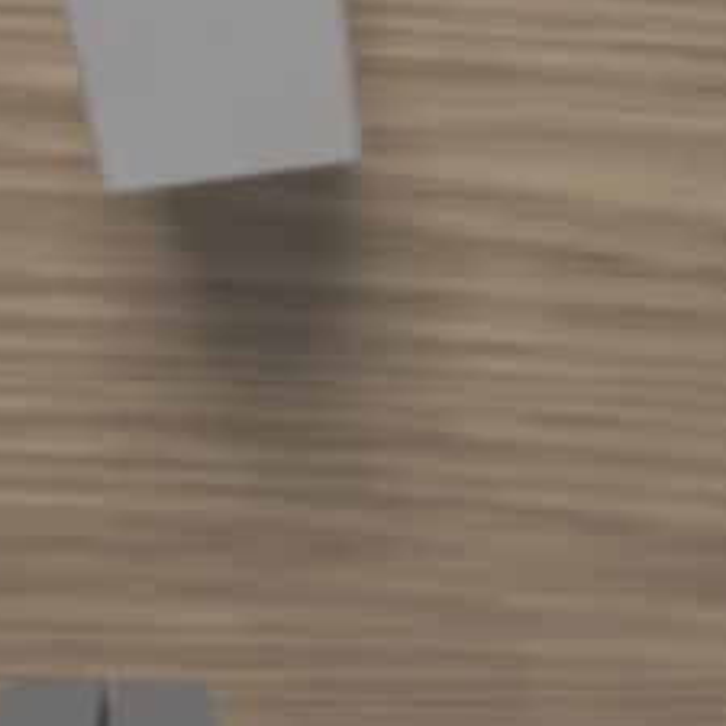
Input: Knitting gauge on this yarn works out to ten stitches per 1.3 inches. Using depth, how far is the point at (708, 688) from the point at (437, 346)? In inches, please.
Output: 5 inches
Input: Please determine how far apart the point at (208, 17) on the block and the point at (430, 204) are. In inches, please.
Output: 3 inches
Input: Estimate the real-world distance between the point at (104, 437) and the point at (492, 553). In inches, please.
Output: 4 inches
